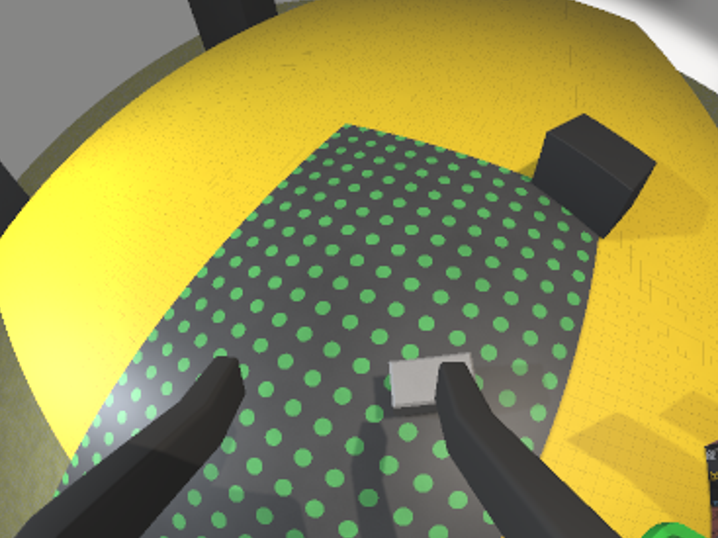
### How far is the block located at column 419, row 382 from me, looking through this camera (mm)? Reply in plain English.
I'd estimate 150 millimeters.

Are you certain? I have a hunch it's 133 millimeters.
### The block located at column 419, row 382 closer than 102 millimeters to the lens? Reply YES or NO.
NO

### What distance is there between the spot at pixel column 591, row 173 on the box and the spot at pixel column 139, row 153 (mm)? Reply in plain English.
roughly 512 millimeters

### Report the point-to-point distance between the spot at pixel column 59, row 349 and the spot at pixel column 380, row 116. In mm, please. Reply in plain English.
It comes to 393 millimeters.

